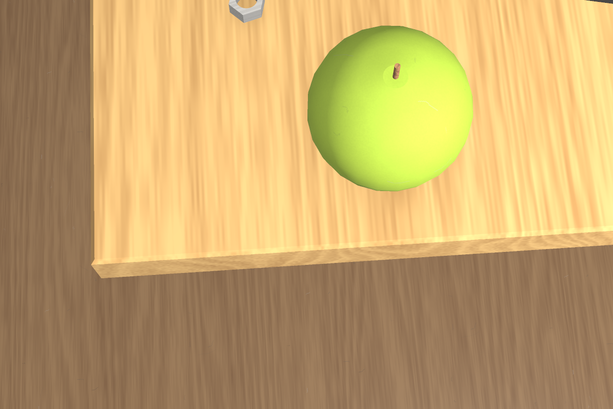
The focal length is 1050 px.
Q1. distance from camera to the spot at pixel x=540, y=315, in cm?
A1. 127.6

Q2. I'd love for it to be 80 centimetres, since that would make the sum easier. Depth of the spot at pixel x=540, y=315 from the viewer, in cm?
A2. 127.6

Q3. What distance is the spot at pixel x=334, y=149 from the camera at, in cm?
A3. 45

